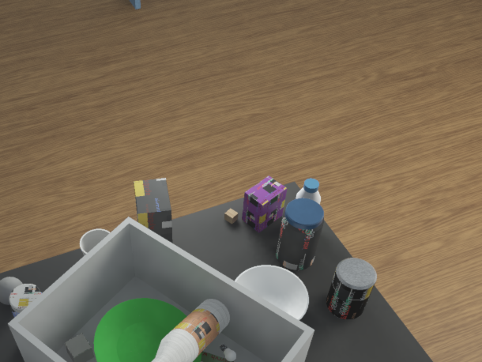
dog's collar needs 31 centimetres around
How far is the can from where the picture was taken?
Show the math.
Real span: about 12.5 cm
Endpoints: (338, 317), (362, 259)
Span in pixels = sqrt((362 - 338)^2 + (317 - 259)^2) = 63 px
Focal length: about 580 px
Distance = focal length * real span / span in pixels = 580 * 12.5 / 63 = 115.1 cm
